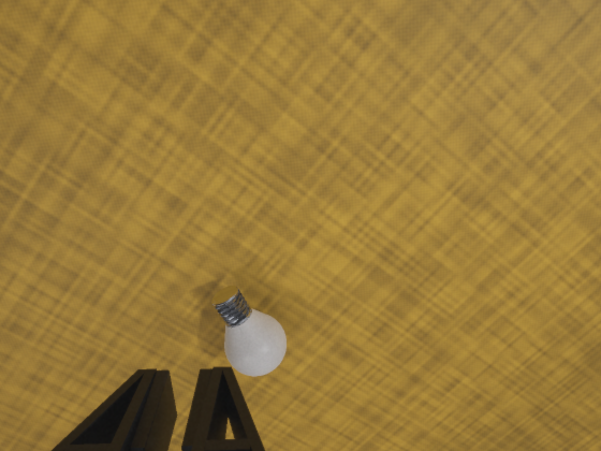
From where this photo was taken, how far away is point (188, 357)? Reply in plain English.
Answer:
About 22 cm from the camera.
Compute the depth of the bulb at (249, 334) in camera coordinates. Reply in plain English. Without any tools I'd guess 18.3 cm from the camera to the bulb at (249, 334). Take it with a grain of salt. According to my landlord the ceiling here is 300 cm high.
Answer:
Somewhere near 19.1 cm.
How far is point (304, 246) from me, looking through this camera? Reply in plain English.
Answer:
It's roughly 19.9 cm from the lens.
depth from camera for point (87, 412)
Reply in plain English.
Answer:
About 23.1 cm.
